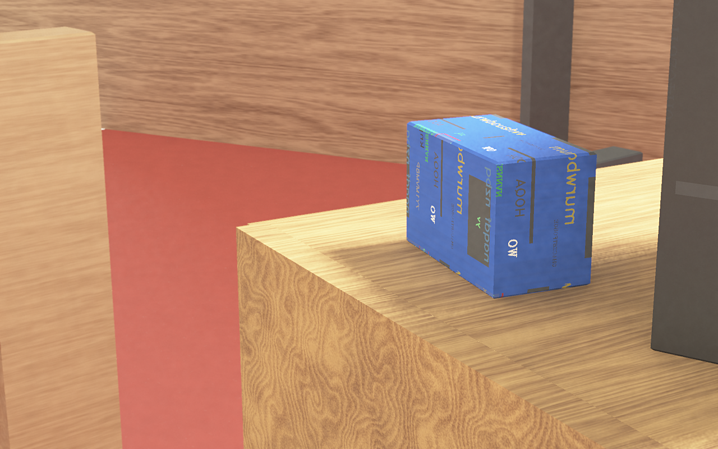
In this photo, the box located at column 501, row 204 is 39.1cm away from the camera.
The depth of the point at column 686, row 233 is 34.2cm.
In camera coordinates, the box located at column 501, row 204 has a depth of 39.1cm.
